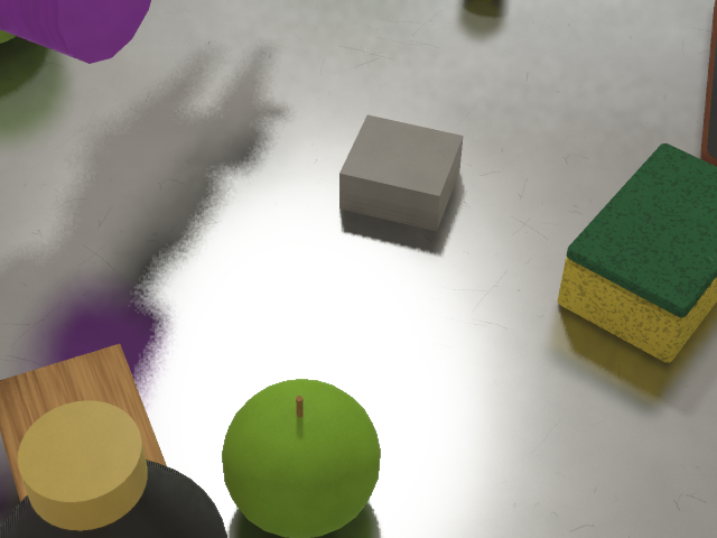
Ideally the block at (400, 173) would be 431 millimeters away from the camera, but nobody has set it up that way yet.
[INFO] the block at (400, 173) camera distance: 600 millimeters
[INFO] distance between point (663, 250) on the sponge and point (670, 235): 10 millimeters
